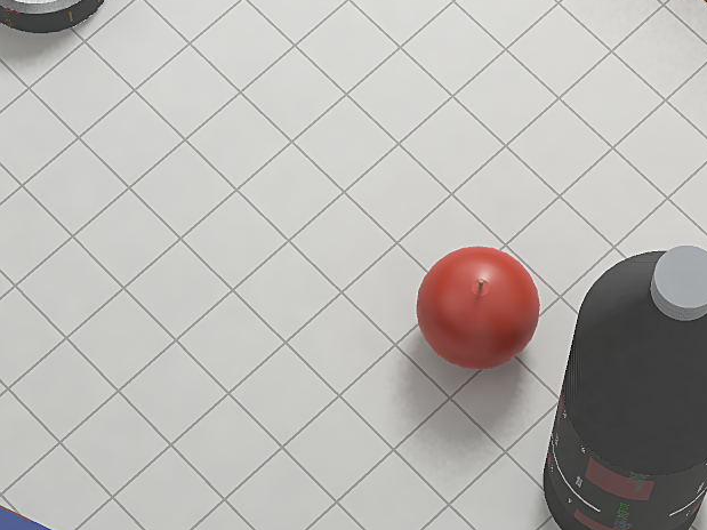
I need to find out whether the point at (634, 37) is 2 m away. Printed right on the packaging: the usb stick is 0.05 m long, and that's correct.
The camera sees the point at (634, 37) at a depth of 1.62 m.
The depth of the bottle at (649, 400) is 1.28 m.
